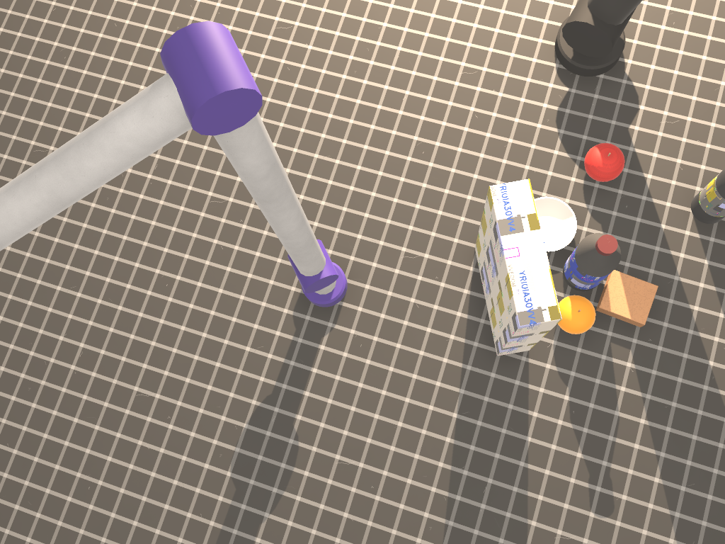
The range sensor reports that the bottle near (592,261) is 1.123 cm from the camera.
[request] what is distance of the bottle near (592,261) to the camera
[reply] 1.123 cm can't be right. It looks like about 1.123 metres.
